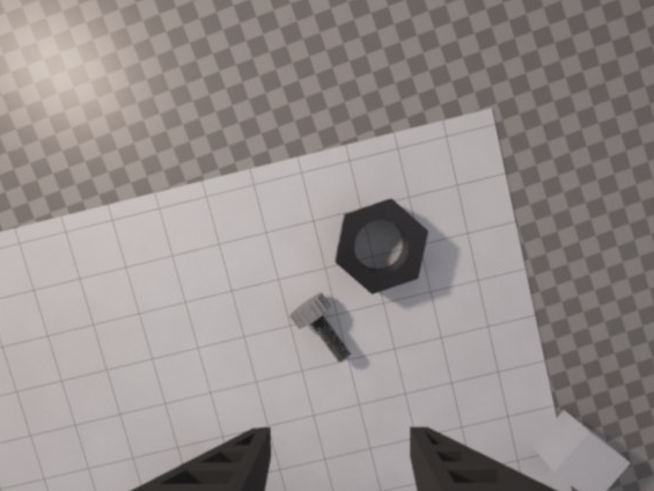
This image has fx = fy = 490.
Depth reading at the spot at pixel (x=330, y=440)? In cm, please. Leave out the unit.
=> 24.9
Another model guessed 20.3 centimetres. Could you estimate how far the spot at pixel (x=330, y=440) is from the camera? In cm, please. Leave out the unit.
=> 24.9
